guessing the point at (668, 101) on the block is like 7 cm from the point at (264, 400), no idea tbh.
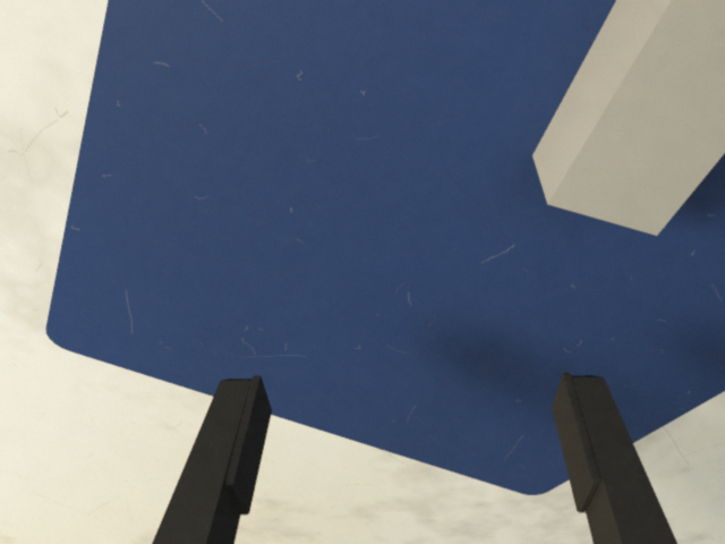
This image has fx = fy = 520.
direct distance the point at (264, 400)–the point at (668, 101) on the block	10 cm
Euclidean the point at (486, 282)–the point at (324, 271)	5 cm
